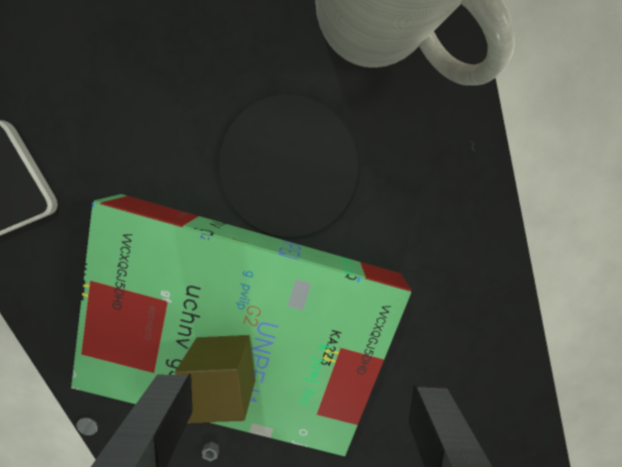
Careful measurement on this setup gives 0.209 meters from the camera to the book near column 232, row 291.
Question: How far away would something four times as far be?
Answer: 0.836 meters.

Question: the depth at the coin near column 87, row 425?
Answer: Roughly 0.273 meters.

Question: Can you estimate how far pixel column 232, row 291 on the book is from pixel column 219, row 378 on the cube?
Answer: Roughly 0.051 meters.

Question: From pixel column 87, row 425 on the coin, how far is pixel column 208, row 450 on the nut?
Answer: Roughly 0.103 meters.

